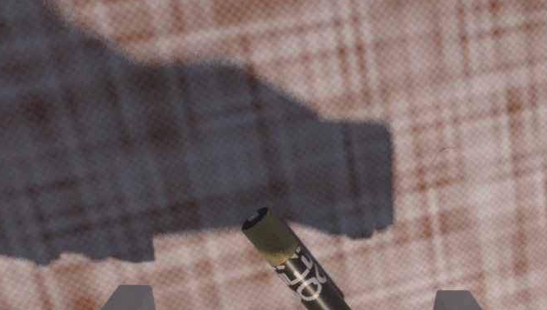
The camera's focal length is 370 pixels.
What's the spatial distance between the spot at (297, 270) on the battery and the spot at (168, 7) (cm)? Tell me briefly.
About 8.2 cm apart.
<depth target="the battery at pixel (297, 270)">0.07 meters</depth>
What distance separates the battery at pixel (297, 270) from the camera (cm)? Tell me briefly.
It's 7 cm, as stated.
